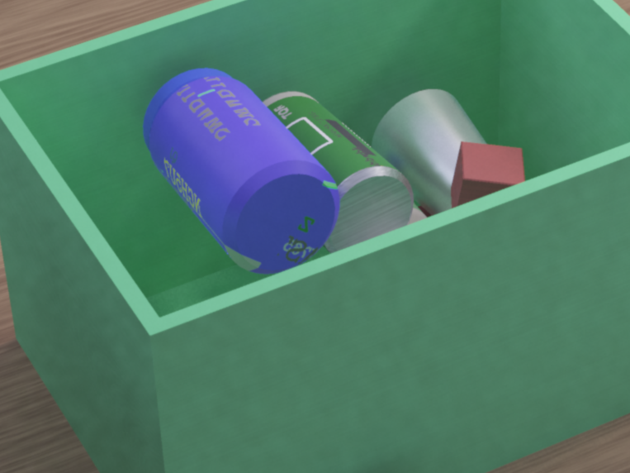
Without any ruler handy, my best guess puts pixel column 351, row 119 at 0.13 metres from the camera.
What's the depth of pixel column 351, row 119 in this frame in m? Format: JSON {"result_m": 1.63}
